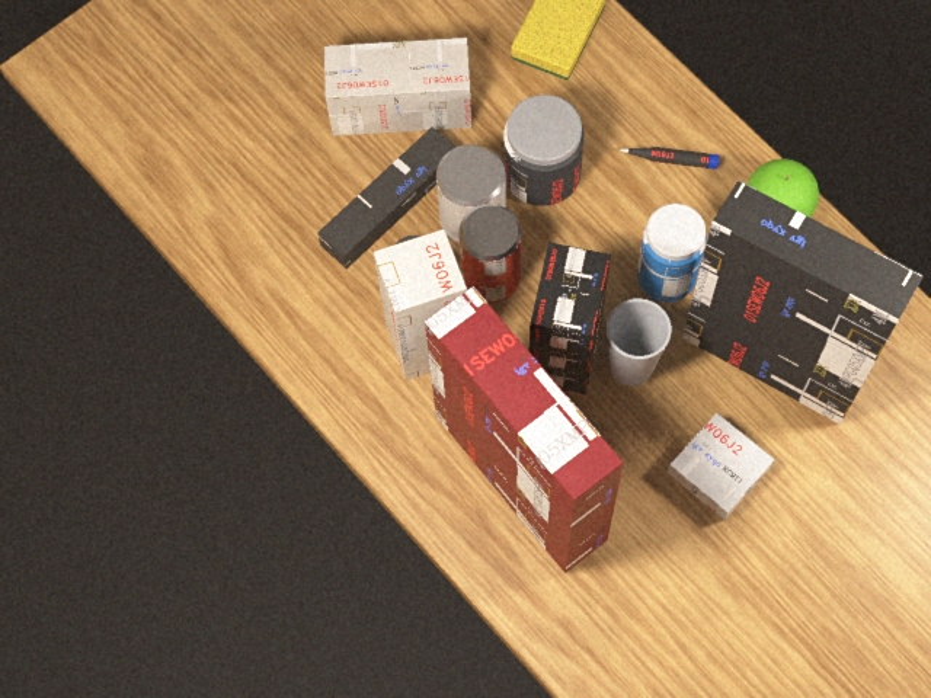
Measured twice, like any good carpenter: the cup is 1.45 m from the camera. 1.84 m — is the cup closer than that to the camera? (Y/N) Y.
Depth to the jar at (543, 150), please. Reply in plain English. The distance from the camera to the jar at (543, 150) is 1.44 m.
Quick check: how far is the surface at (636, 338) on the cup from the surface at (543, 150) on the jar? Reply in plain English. The 3D distance between the surface at (636, 338) on the cup and the surface at (543, 150) on the jar comes to 0.17 m.
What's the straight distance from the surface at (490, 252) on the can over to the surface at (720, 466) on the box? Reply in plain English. The surface at (490, 252) on the can and the surface at (720, 466) on the box are 0.25 m apart.
